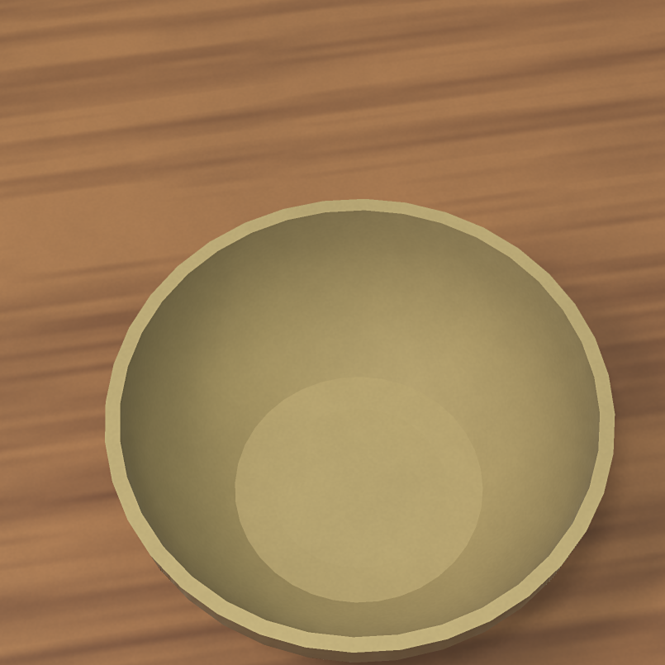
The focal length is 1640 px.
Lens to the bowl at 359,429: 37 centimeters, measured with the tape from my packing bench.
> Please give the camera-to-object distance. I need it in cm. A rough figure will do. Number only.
37
